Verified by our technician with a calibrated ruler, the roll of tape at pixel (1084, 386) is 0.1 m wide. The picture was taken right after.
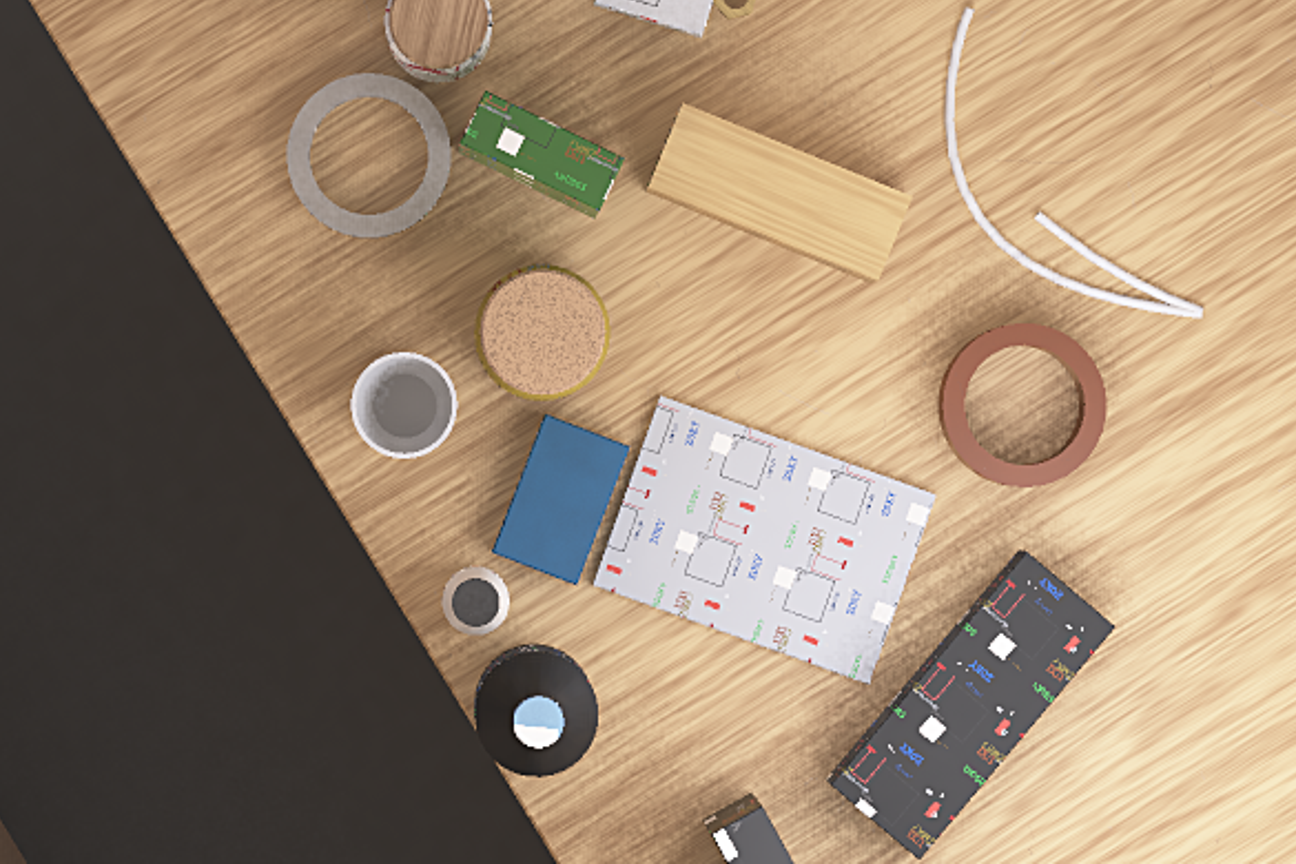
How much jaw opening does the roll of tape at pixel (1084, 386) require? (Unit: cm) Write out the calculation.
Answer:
True size: about 10.0 cm (your figure)
So the width is 10.0 cm.
